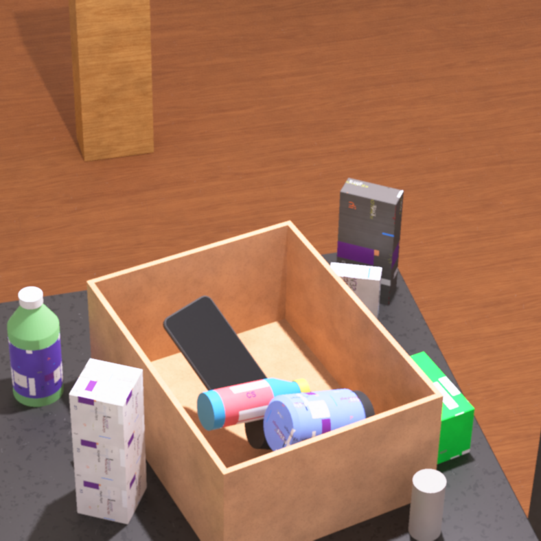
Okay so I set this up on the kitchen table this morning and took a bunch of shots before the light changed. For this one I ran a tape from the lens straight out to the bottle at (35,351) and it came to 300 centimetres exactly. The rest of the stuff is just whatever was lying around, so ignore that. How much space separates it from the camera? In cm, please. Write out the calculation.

Depth ≈ 300.0 cm (given)
There's nothing to calculate: the depth is 300.0 cm.
